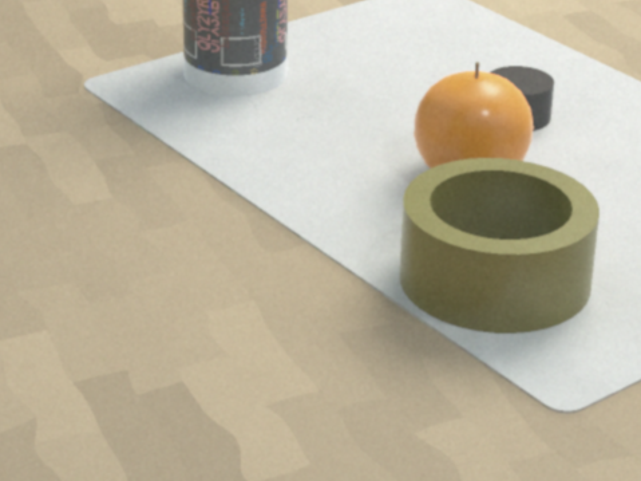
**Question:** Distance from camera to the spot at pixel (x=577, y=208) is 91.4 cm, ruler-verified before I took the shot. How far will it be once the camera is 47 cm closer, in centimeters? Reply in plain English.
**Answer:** That would be 44.4 cm.

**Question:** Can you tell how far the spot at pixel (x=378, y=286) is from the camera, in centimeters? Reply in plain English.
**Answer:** 93.4 cm.

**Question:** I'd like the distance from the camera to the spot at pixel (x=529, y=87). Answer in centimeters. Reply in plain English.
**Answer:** The camera is 109.1 cm from the spot at pixel (x=529, y=87).

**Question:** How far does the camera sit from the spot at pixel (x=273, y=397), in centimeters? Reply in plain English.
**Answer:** 84.7 cm from the camera.

